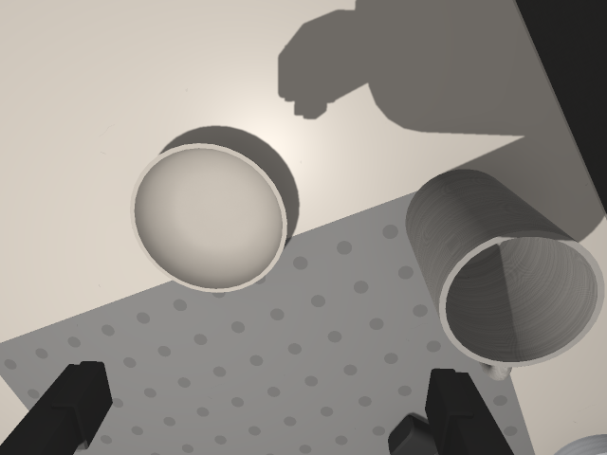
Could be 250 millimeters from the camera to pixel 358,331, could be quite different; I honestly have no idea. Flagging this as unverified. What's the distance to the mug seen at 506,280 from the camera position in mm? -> Approx. 269 mm.
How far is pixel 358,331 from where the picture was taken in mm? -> Approx. 338 mm.
